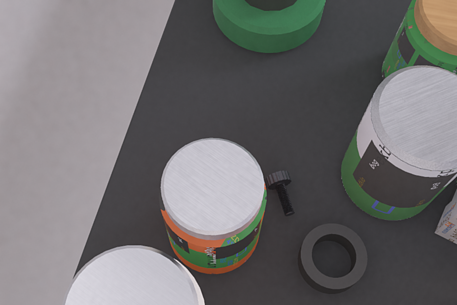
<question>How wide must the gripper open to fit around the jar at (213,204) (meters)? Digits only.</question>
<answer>0.066</answer>
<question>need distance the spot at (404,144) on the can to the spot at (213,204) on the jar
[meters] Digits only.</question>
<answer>0.122</answer>
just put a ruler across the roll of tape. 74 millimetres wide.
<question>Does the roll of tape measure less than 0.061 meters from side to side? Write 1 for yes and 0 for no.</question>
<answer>0</answer>
